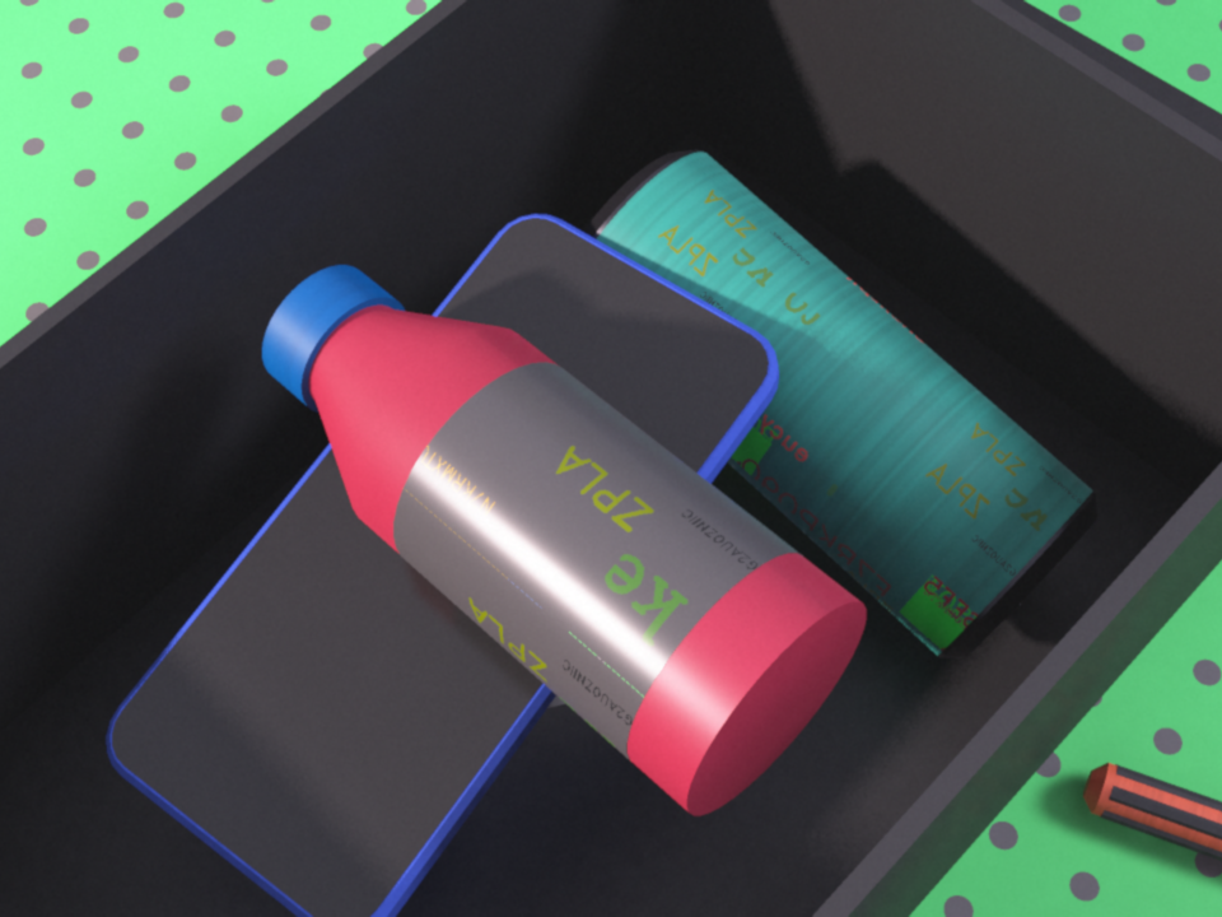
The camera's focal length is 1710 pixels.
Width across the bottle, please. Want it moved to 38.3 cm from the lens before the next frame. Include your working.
Depth ≈ 33.4 cm
Edges: (465, 613), (622, 414)
Size in the image = √((622 - 465)² + (613 - 414)²) = 253 px
Real size = depth × size in the image / focal length = 33.4 × 253 / 1710 = 4.9 cm
